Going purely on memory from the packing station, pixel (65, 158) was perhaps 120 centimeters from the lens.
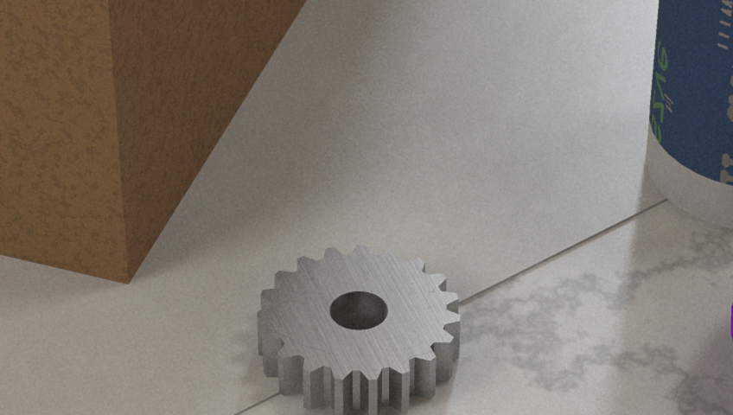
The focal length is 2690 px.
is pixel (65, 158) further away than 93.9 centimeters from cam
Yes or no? no
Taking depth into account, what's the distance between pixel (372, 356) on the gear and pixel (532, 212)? roughly 8.7 centimeters
